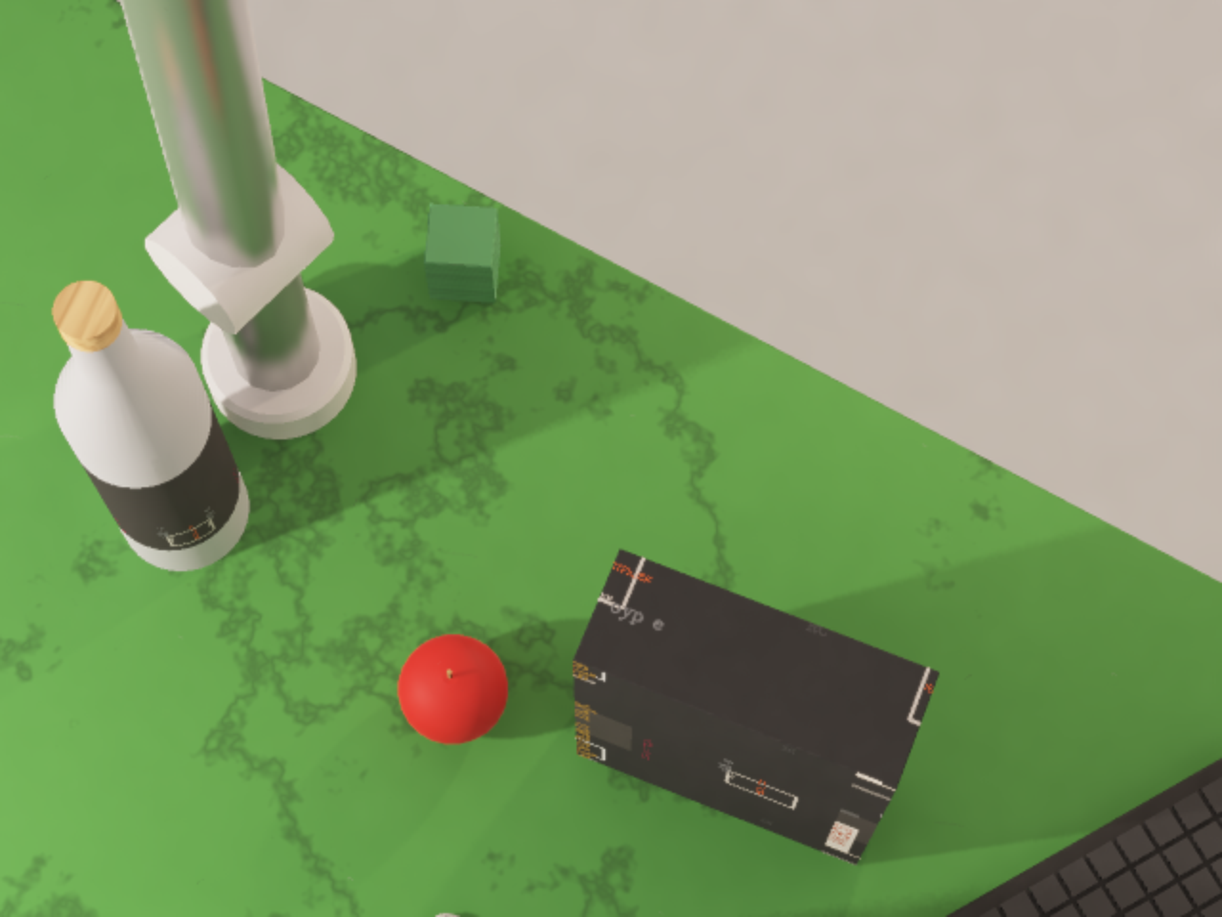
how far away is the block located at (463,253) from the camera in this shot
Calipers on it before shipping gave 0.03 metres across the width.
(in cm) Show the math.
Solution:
Physical size ≈ 3.0 cm, as given
Edge pixels: (427, 251), (499, 255)
Apparent size = √((499 − 427)² + (255 − 251)²) = 72 px
Focal length ≈ 2490 px
Depth = focal length × physical size / apparent size = 2490 × 3.0 / 72 = 103.8 cm
